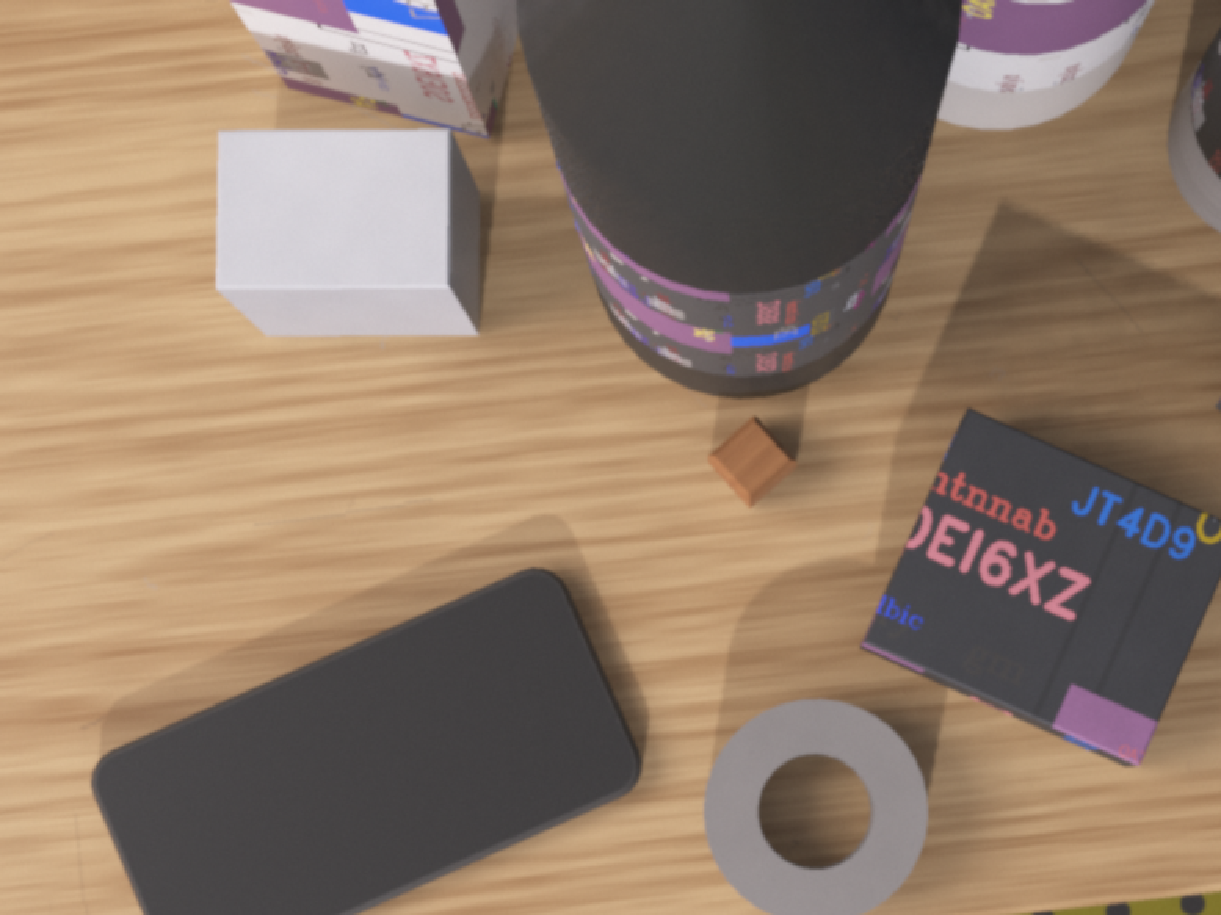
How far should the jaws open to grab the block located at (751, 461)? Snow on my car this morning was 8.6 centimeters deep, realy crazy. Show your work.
Distance ≈ 70.4 cm
Edge pixels: (727, 484), (776, 440)
Apparent size = √((776 − 727)² + (484 − 440)²) = 66 px
Focal length ≈ 2520 px
Actual size = distance × apparent size ÷ focal length = 70.4 × 66 ÷ 2520 = 1.8 cm
